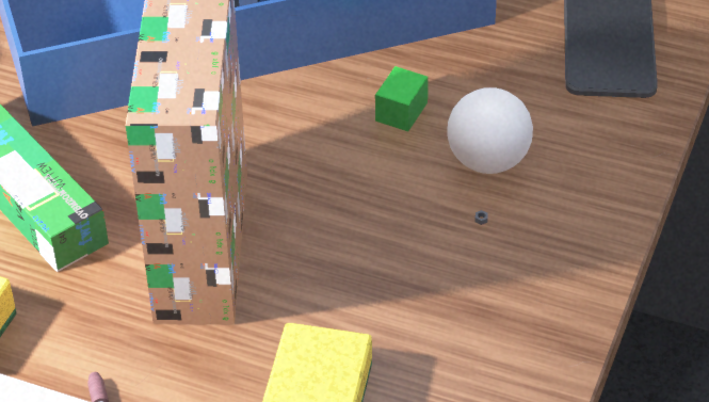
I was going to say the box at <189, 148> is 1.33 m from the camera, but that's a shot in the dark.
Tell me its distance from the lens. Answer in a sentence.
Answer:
It's roughly 1.2 m from the lens.
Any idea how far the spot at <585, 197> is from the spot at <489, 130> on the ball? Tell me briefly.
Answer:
Around 0.1 m, point to point.
